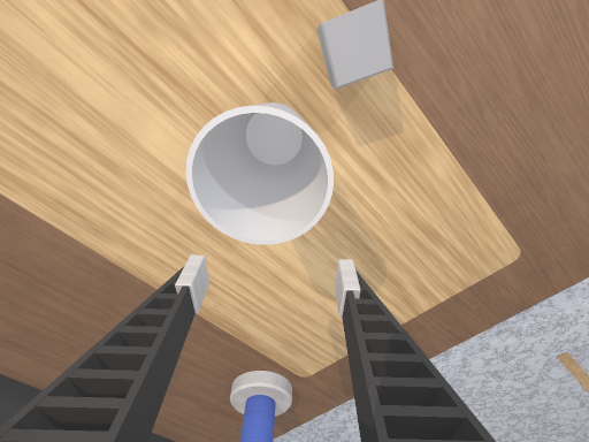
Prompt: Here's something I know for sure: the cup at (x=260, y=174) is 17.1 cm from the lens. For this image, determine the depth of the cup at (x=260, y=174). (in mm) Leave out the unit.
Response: 171

